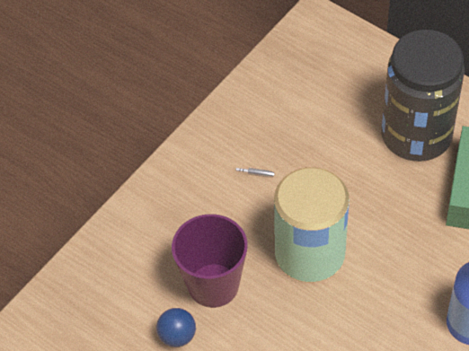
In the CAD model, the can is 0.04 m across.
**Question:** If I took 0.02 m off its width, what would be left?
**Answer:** That would be 0.02 m.

